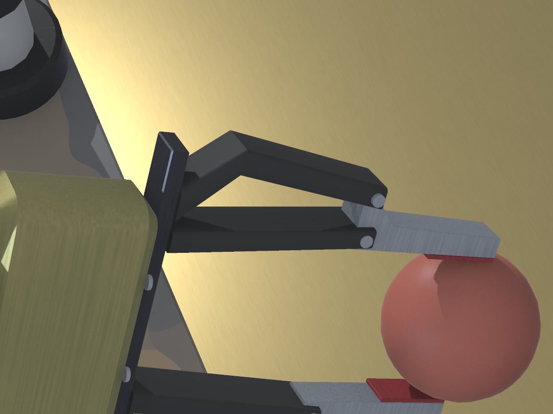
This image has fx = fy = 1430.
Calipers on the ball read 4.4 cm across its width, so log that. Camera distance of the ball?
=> around 38.6 cm
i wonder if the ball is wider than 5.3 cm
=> no
